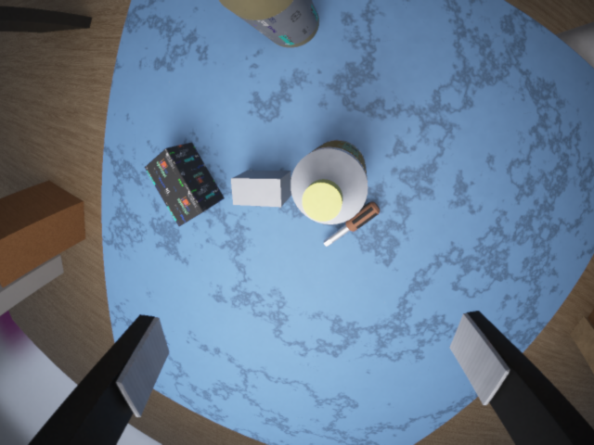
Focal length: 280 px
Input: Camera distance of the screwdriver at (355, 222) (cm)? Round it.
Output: 35 cm
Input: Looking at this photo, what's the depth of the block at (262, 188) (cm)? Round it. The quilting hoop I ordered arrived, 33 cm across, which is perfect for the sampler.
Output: 32 cm
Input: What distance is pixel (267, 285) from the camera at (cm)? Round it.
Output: 43 cm
